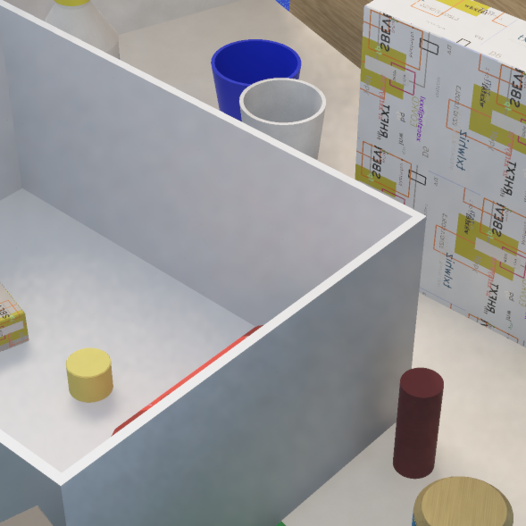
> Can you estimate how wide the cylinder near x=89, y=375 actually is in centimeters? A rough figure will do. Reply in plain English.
About 3 cm.
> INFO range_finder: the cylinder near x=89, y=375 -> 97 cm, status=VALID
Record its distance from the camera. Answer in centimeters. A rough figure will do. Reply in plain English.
That's 97 cm.
